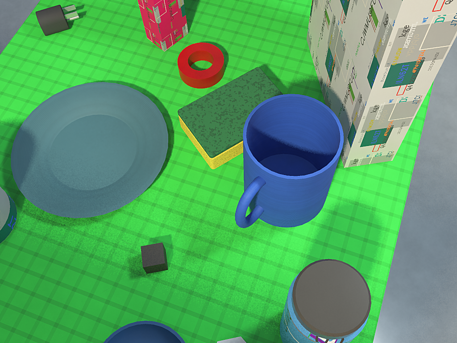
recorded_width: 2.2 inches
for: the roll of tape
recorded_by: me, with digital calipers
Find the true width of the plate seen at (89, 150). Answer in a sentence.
The true width of the plate seen at (89, 150) is 6.9 inches.
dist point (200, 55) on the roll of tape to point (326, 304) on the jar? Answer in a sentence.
The vector from point (200, 55) on the roll of tape to point (326, 304) on the jar has a length of 14.9 inches.
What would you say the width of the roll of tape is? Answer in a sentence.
The physical width of the roll of tape comes out to 2.2 inches.
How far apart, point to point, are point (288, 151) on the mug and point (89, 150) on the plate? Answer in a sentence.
The segment joining point (288, 151) on the mug and point (89, 150) on the plate has a length of 9 inches.
